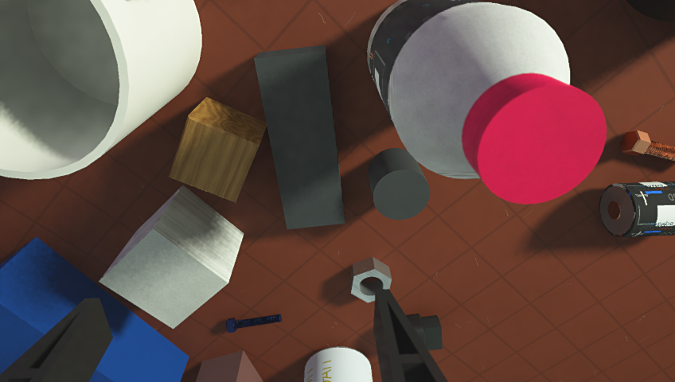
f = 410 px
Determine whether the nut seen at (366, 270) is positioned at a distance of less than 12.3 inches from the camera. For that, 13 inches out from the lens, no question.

No.

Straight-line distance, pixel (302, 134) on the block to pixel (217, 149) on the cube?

2.1 inches.

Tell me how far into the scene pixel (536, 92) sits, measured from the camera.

4.3 inches.

